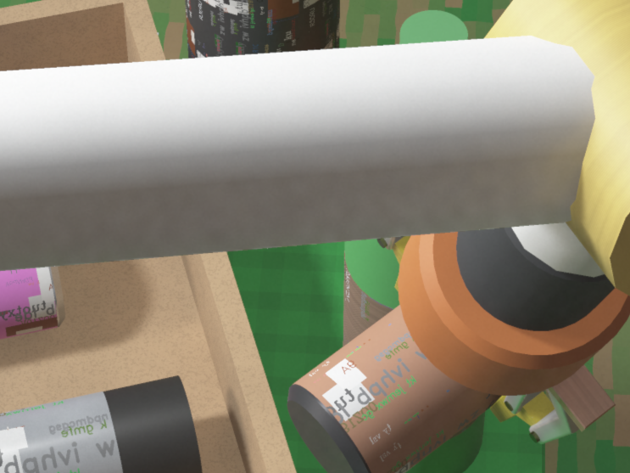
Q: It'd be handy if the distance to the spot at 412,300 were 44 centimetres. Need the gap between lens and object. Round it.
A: 80 centimetres
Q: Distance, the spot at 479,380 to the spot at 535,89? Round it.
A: 21 centimetres
